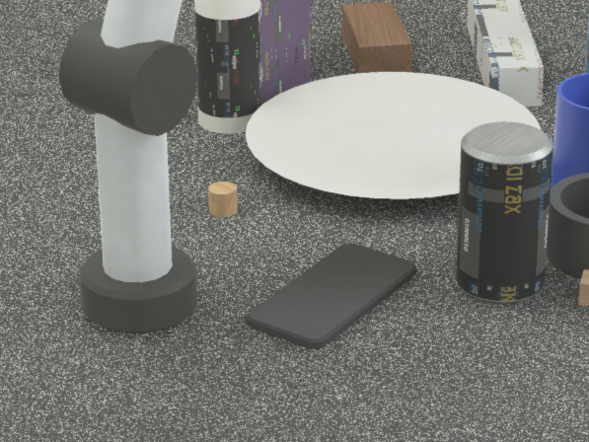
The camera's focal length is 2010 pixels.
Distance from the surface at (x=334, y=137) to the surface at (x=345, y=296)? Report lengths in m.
About 0.28m
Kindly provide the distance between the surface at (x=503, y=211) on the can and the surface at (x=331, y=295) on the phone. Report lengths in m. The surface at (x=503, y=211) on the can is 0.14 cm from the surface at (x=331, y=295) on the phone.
0.14 cm can't be right. It looks like about 0.14m.
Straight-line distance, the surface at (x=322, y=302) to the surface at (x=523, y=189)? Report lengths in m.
About 0.17m
